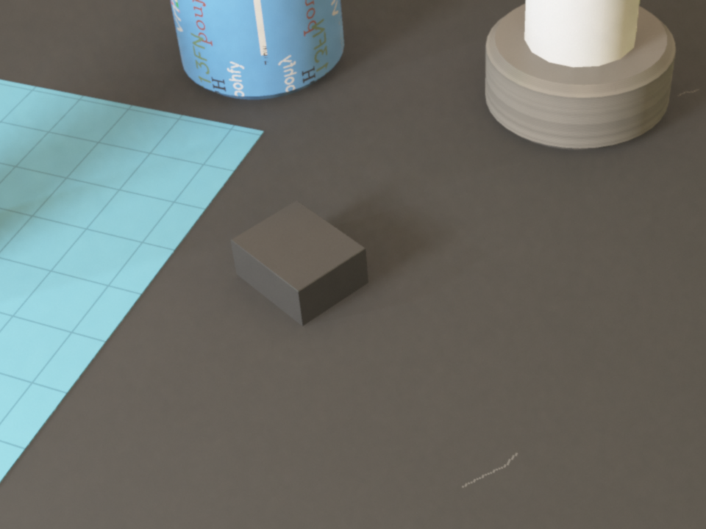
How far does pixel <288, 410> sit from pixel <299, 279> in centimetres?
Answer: ~5.3 cm
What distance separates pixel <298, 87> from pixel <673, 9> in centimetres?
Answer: ~20 cm
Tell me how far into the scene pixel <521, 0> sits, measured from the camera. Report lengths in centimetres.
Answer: ~64.2 cm
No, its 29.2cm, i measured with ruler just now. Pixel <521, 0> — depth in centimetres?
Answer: 29.2 cm
